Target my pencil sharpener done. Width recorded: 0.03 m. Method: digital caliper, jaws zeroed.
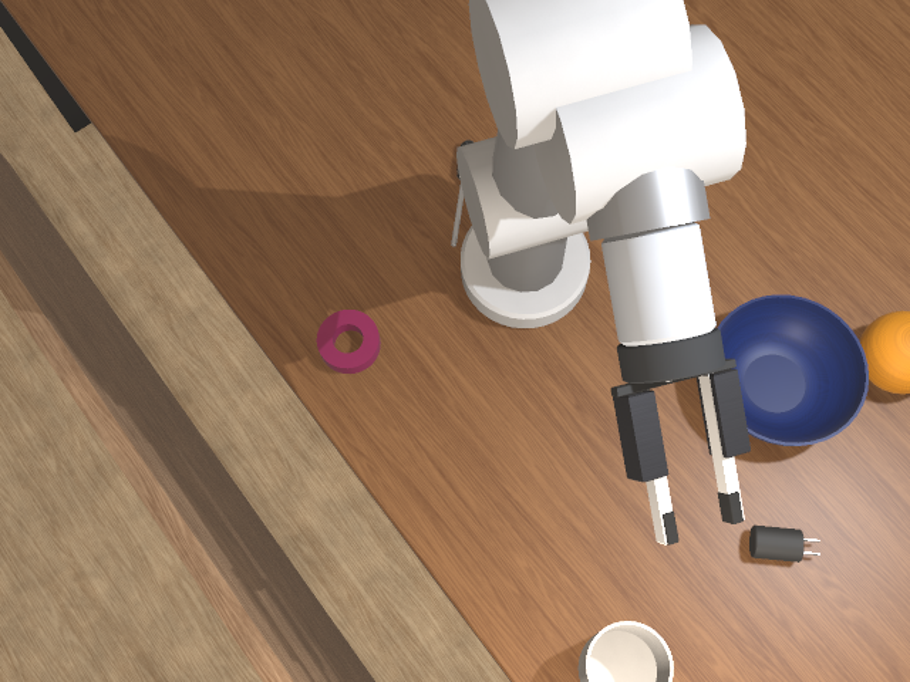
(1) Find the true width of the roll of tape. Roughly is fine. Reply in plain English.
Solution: I'd estimate 0.06 m.
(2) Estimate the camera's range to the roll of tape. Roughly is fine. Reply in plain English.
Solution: Around 1.09 m.
